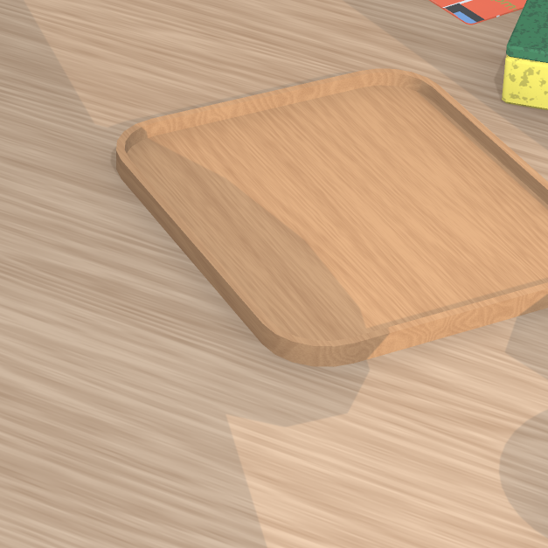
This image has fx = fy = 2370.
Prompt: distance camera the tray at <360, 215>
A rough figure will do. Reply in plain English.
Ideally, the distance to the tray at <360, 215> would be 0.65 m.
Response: The distance between the lens and the tray at <360, 215> is 1.03 m.

